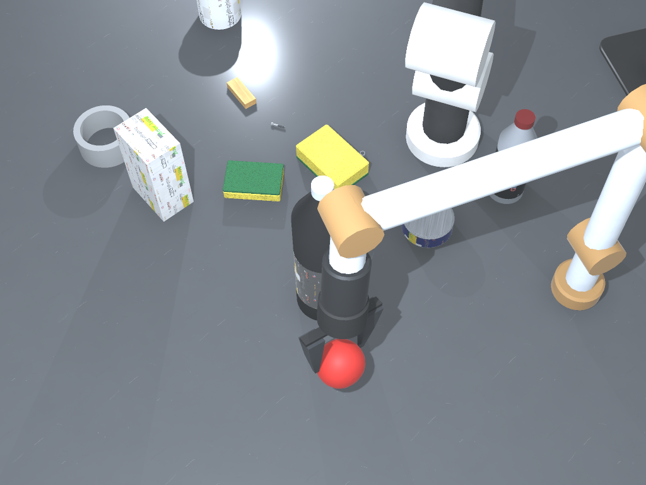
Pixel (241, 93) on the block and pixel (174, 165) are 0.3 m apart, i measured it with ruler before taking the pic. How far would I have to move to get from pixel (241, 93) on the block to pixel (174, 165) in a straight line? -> 0.3 m.
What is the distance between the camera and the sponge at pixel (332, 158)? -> 1.7 m.
